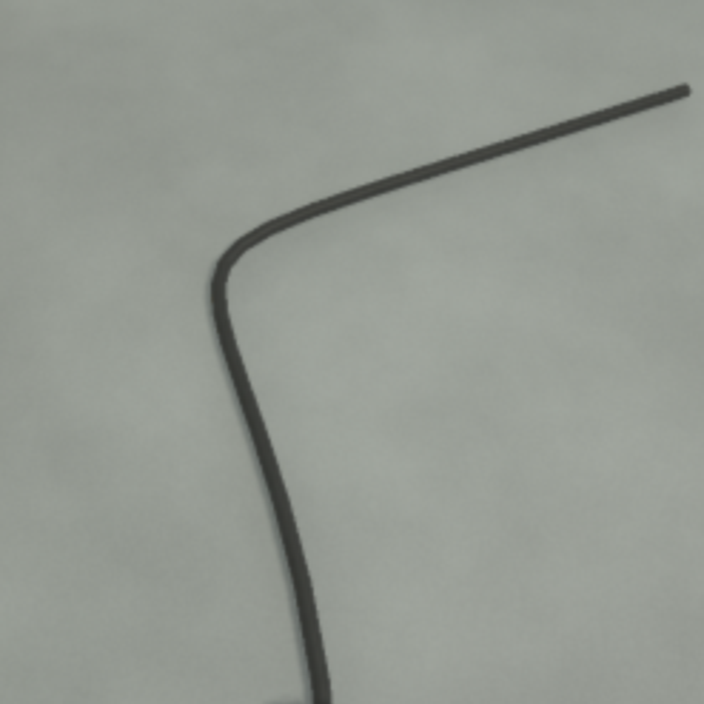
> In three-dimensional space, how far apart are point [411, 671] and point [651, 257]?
approx. 10.7 centimetres
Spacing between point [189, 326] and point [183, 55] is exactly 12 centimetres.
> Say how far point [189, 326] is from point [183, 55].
12 centimetres
